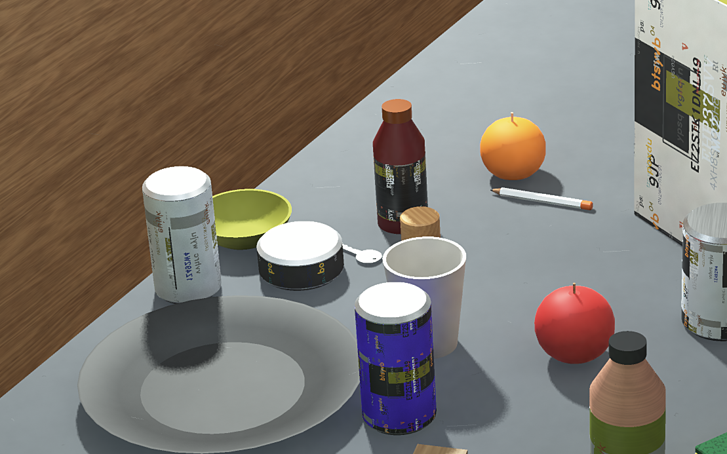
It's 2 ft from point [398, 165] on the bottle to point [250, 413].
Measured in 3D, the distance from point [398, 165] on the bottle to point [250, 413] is 2 ft.
